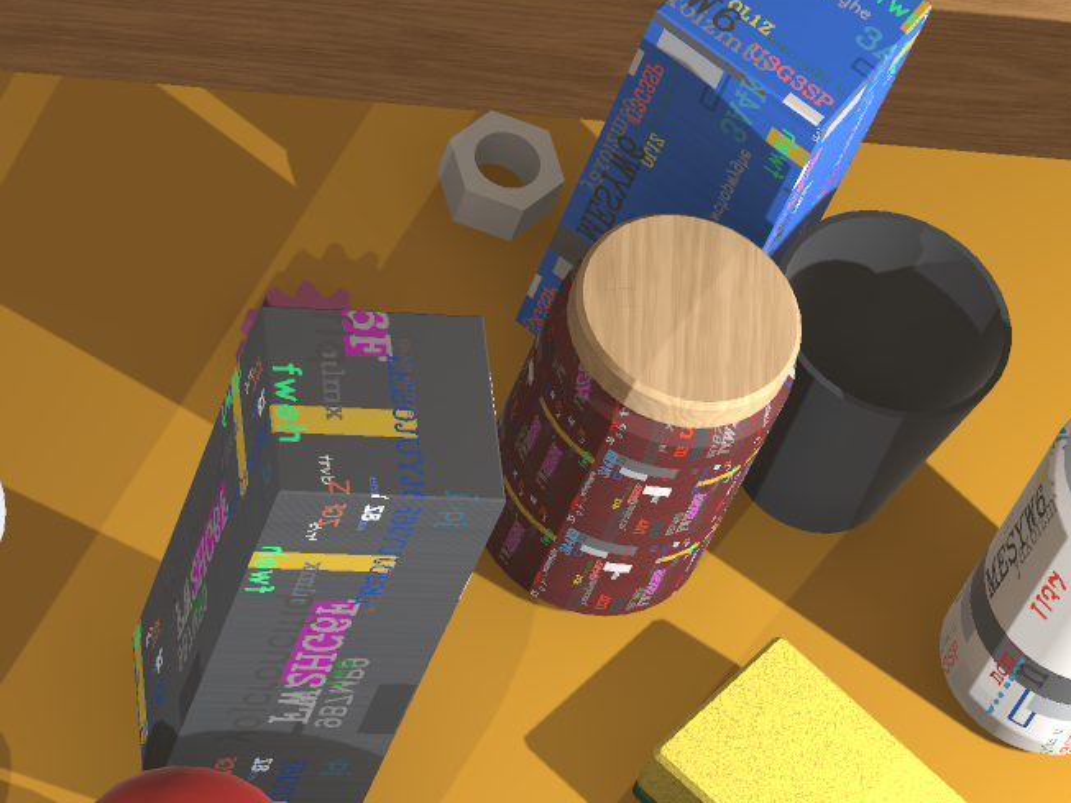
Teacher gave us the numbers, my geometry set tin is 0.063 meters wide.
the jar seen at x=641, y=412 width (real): 0.08 meters
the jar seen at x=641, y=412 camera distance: 1.78 meters
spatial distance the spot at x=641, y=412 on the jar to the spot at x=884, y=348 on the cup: 0.18 meters
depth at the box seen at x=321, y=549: 1.65 meters
